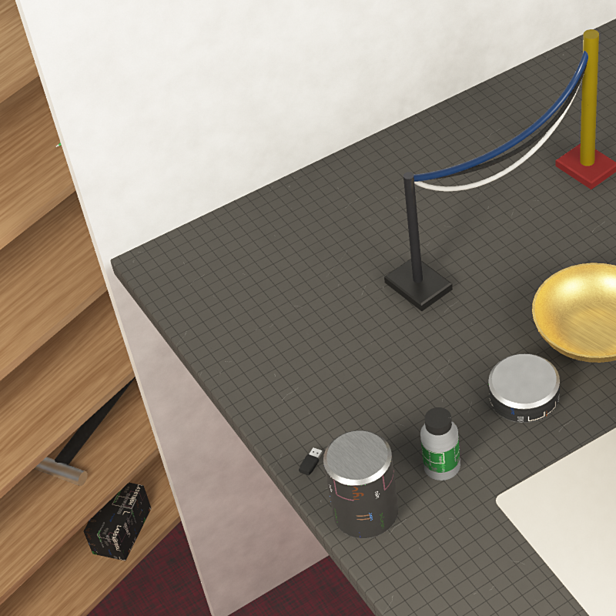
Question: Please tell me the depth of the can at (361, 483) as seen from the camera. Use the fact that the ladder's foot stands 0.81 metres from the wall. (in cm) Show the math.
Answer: Actual span ≈ 12.5 cm
Edge pixels: (354, 430), (367, 537)
Span in pixels = √((367 − 354)² + (537 − 430)²) = 108 px
Focal length ≈ 1480 px
Distance = focal length × actual span / span in pixels = 1480 × 12.5 / 108 = 171.3 cm
